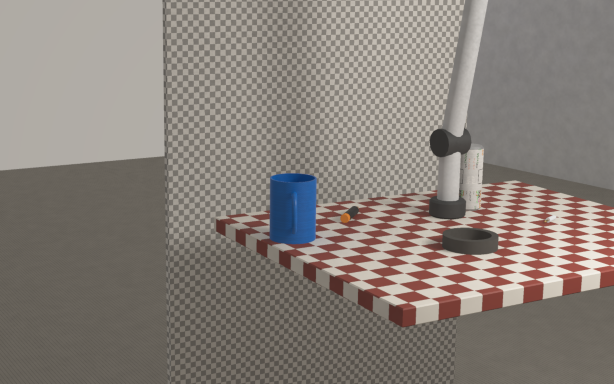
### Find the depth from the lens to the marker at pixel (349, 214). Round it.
7 ft.

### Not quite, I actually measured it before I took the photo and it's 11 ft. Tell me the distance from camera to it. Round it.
11 ft.

